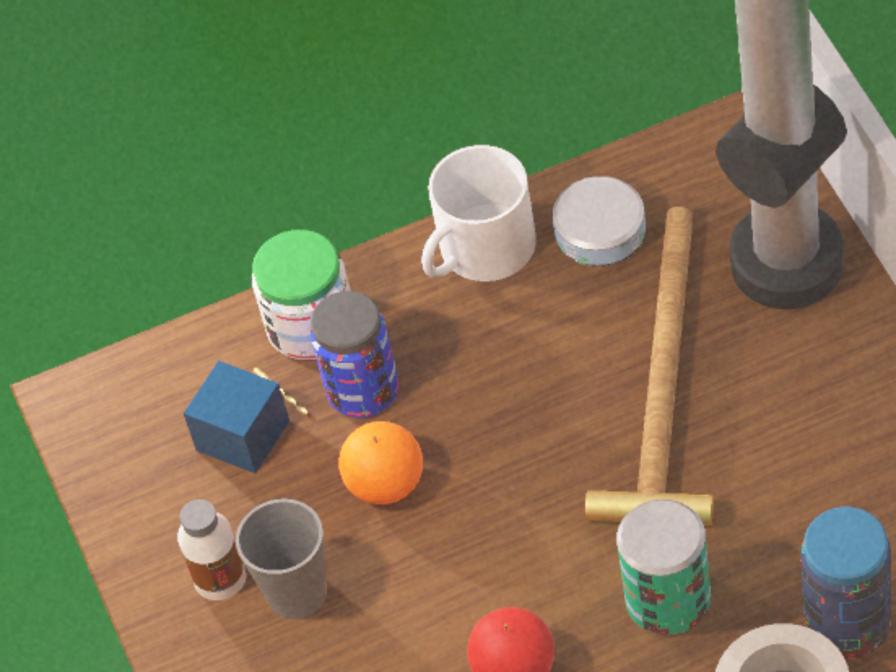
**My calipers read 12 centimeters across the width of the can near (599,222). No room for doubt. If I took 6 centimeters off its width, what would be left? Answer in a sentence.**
It works out to 6 centimeters.

